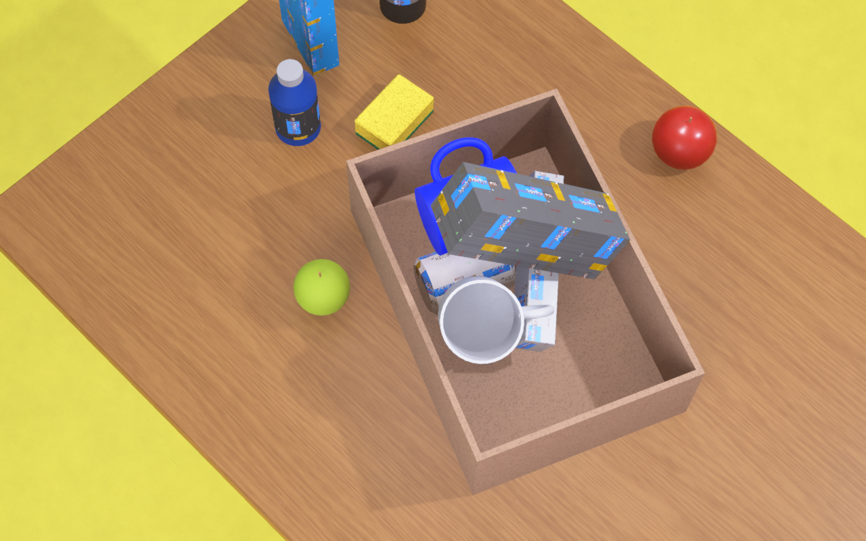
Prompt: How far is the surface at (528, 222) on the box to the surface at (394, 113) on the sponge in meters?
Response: 0.34 m.

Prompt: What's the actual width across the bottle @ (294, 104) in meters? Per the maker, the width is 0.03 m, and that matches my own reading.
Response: 0.03 m.

